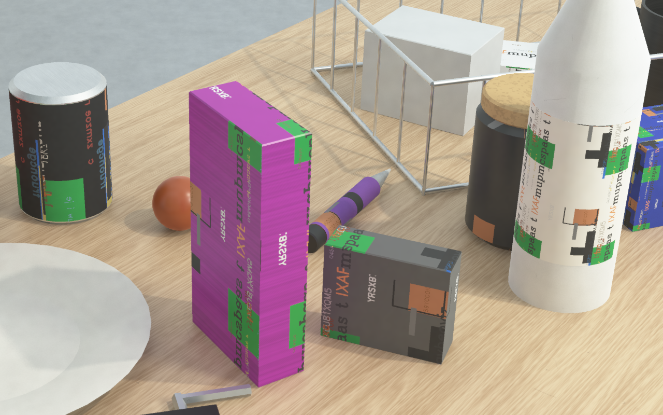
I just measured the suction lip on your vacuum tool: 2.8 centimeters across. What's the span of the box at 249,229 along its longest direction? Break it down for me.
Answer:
Distance from the camera ≈ 81.9 cm
Endpoints: (250, 90), (254, 383)
Size in pixels = √((254 − 250)² + (383 − 90)²) = 293 px
Focal length ≈ 1270 px
Actual size = distance from the camera × size in pixels ÷ focal length = 81.9 × 293 ÷ 1270 = 18.9 cm
